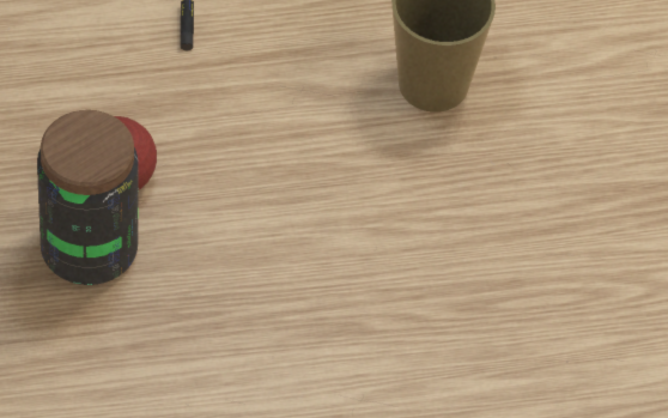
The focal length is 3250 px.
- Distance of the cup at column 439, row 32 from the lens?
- 2.51 meters.
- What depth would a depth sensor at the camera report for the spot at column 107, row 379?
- 2.36 meters.
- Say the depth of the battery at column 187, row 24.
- 2.53 meters.
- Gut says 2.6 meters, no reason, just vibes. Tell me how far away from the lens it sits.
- 2.53 meters.
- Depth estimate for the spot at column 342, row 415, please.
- 2.35 meters.
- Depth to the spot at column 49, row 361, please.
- 2.36 meters.
